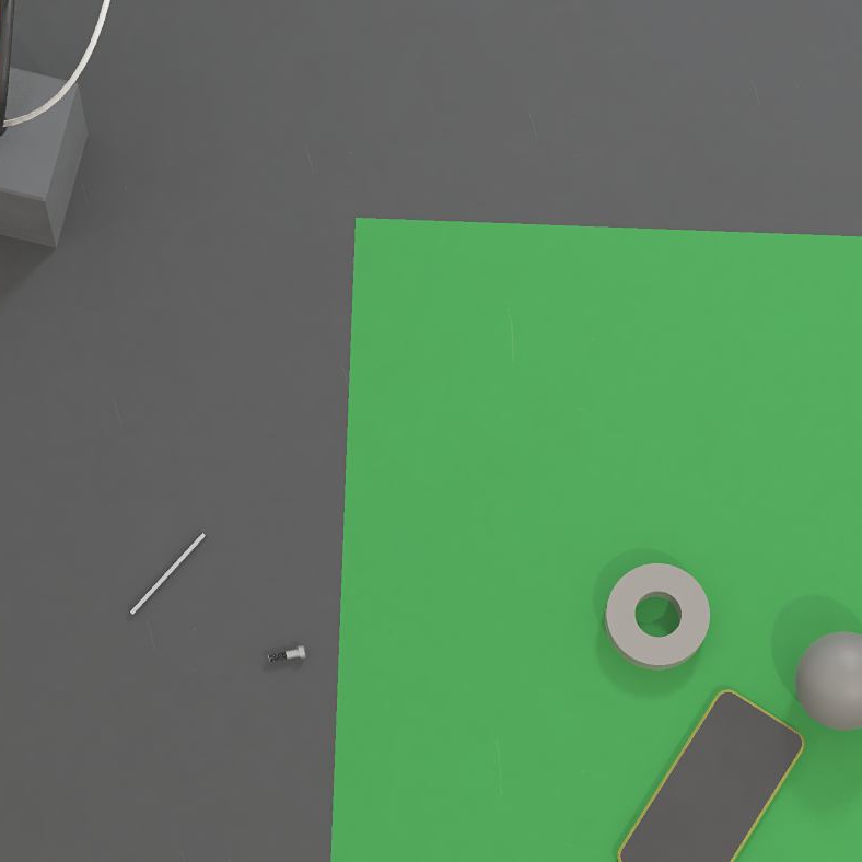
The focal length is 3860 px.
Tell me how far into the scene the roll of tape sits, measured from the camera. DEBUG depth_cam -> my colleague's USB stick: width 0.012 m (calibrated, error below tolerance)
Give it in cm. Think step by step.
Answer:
Real span ≈ 7.1 cm
Opposite edges: (605, 616), (709, 616)
Apparent span = 709 − 605 = 104 px
Distance = focal length × real span ÷ apparent span = 3860 × 7.1 ÷ 104 = 263.5 cm
